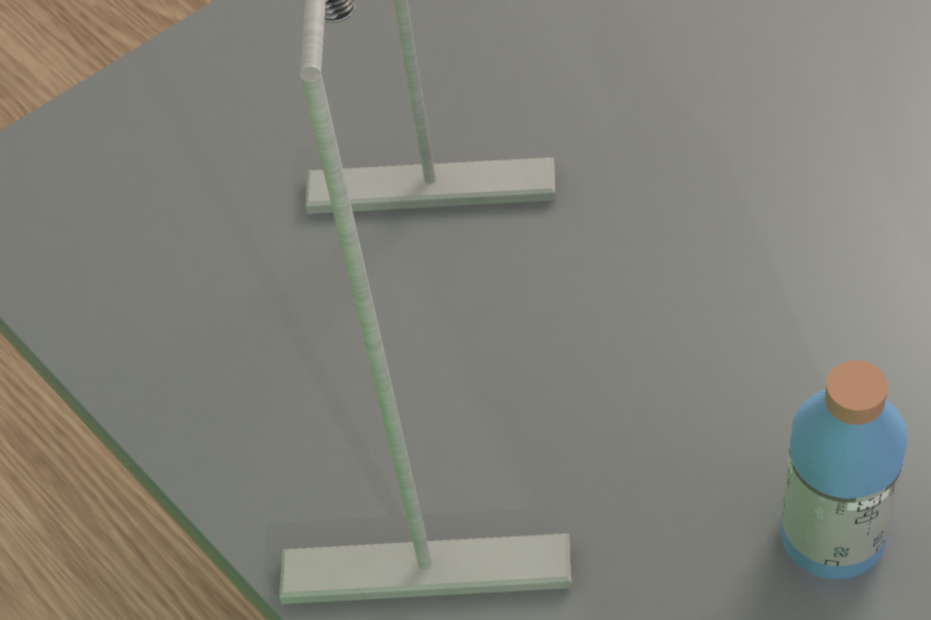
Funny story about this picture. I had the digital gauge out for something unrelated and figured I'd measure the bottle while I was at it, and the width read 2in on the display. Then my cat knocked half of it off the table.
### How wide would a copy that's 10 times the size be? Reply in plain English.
Going by the figure you gave, it's 20in.

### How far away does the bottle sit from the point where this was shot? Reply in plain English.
Depth: 30.9in.

